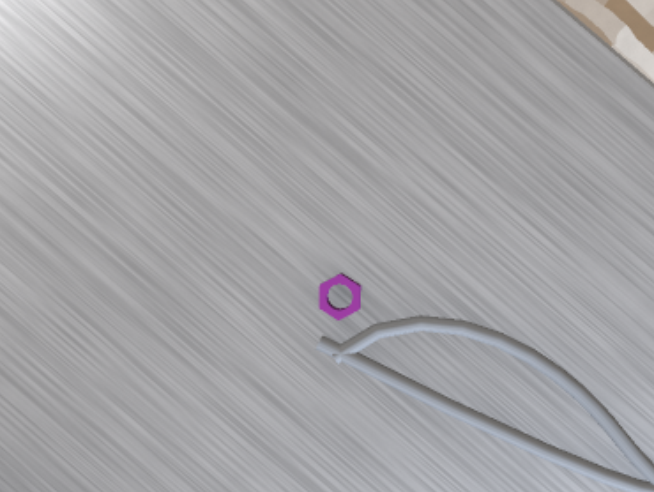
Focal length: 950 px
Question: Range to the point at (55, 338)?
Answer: about 395 millimetres

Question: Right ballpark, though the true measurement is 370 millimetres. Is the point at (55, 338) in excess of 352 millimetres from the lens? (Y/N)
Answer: Y

